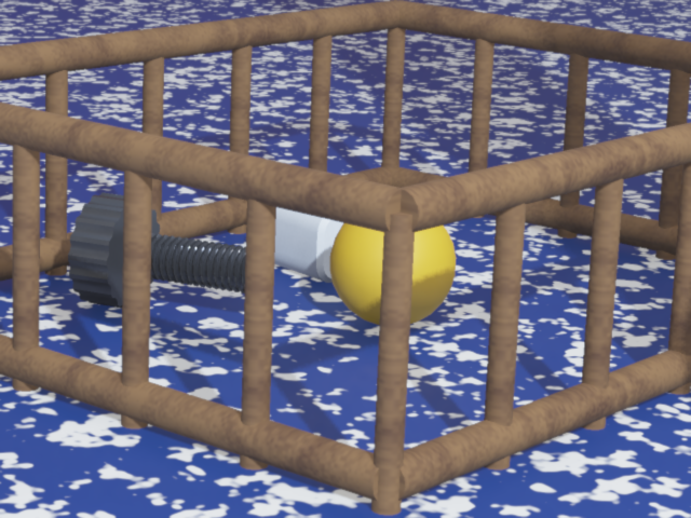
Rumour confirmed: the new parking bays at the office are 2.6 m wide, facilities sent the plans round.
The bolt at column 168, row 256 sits 0.698 m from the camera.
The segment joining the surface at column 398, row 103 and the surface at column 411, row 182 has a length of 0.035 m.
